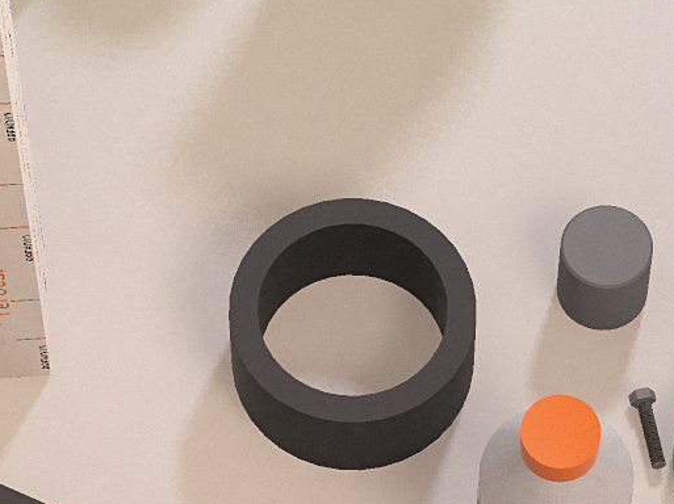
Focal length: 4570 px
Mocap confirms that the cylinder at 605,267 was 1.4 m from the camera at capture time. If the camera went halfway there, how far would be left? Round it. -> 0.7 m
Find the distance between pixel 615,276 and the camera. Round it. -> 1.4 m
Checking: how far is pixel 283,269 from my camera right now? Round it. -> 1.4 m
